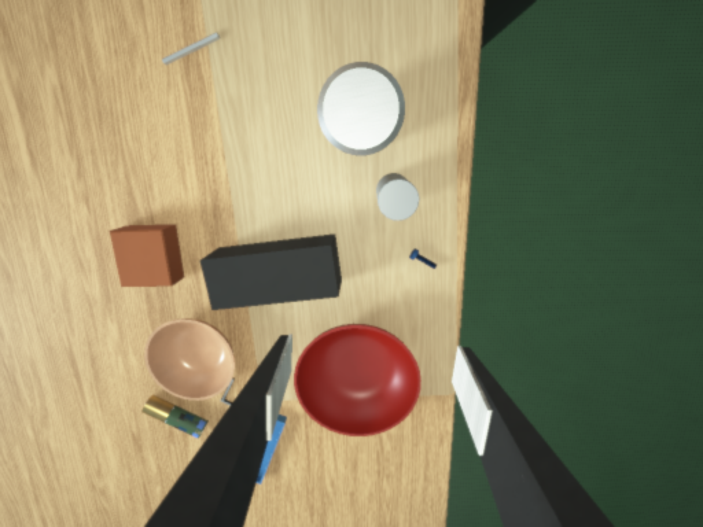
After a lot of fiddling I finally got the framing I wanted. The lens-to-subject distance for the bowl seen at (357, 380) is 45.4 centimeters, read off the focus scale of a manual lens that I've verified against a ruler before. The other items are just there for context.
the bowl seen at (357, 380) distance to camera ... 45.4 centimeters.
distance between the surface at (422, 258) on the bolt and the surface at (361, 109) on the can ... 19.6 centimeters.
